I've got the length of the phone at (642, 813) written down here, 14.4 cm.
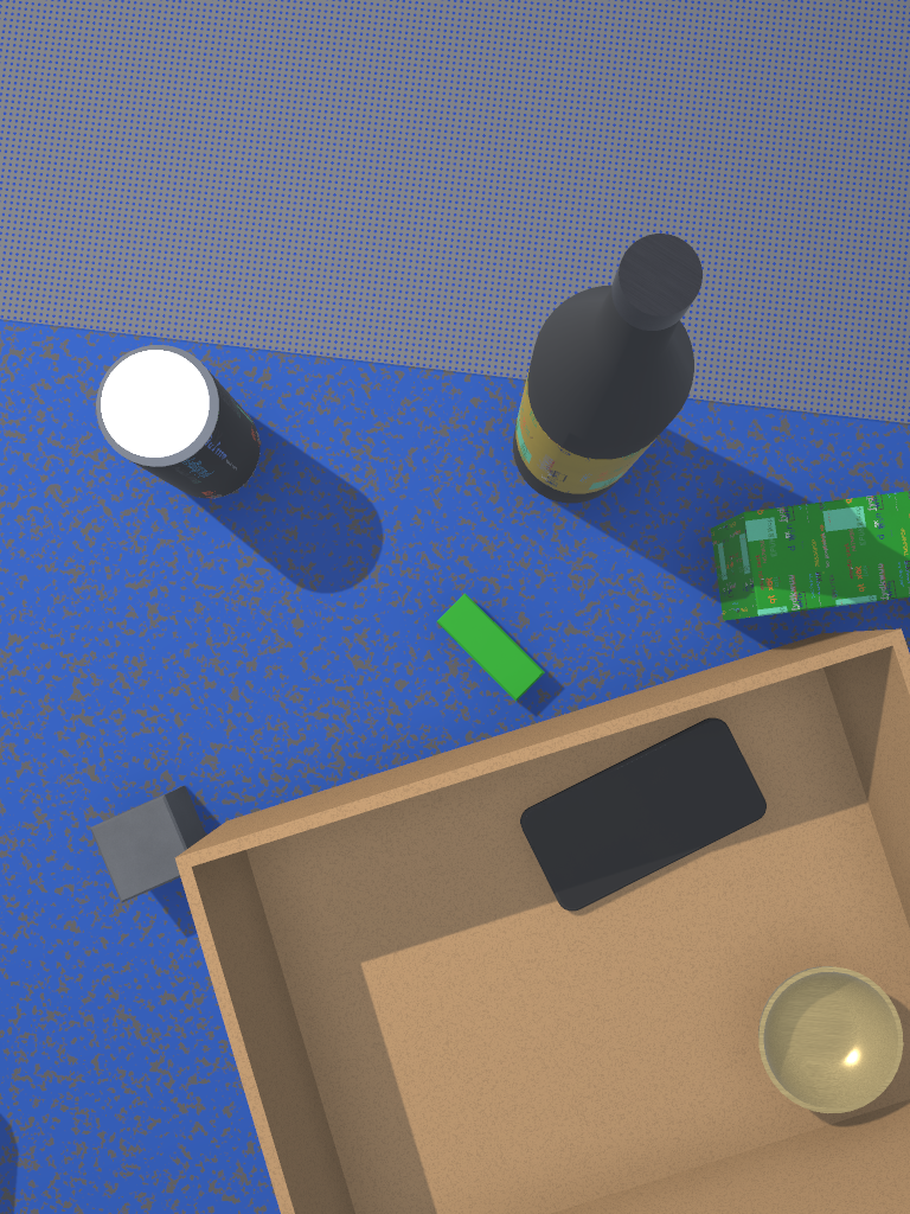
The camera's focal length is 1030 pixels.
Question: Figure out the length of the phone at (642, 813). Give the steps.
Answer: True size = 14.4 cm (given)
So the length is 14.4 cm.
